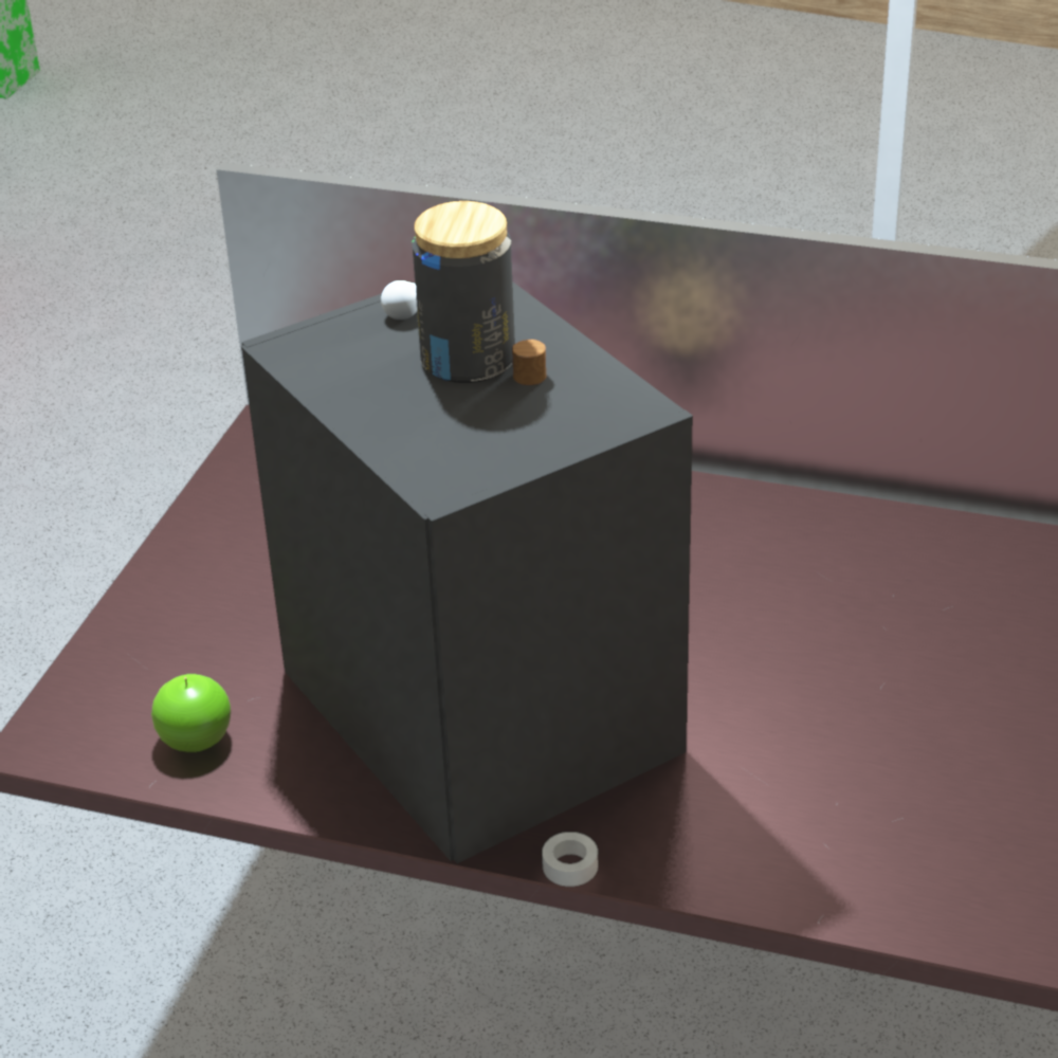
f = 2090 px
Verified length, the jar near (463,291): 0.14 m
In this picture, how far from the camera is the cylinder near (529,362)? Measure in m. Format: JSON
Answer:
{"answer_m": 1.63}
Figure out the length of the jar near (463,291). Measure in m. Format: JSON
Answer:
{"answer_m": 0.14}
